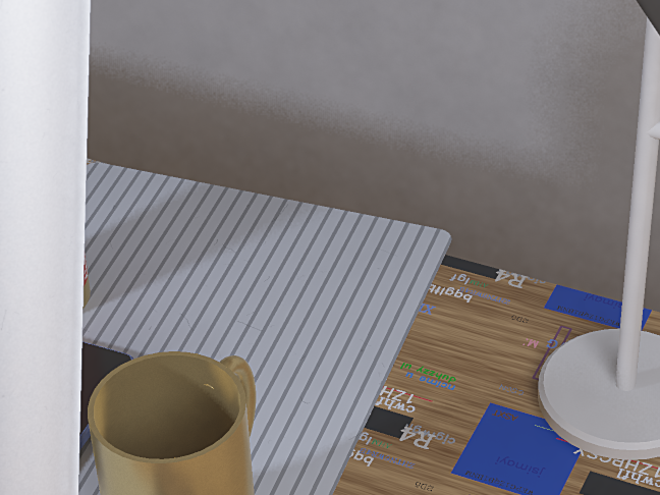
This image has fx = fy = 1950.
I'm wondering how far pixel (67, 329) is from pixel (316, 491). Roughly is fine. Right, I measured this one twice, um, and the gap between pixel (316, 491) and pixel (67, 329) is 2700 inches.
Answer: 2700 inches can't be right. It looks like about 25 inches.
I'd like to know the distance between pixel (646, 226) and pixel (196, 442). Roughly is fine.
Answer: Approximately 11 inches.
